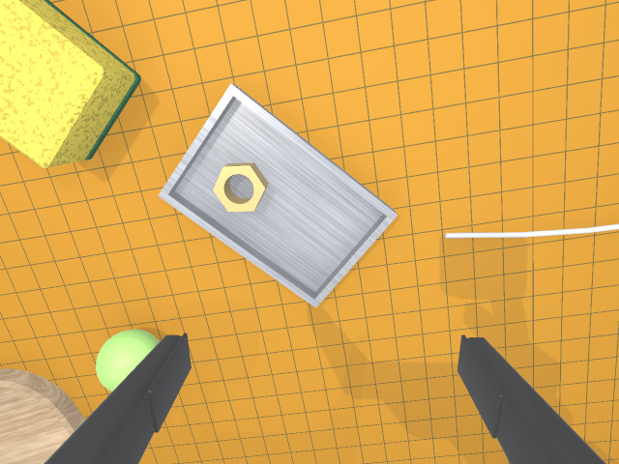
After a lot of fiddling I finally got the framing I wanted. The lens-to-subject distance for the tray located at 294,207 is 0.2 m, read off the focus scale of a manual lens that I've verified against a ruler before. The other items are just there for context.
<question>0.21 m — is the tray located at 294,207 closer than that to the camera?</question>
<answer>yes</answer>
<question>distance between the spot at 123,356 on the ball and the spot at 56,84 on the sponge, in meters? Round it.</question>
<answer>0.13</answer>
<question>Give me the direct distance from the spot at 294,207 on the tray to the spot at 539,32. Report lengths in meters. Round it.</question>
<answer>0.14</answer>
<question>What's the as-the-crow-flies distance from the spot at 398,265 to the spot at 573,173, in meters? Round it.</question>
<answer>0.1</answer>
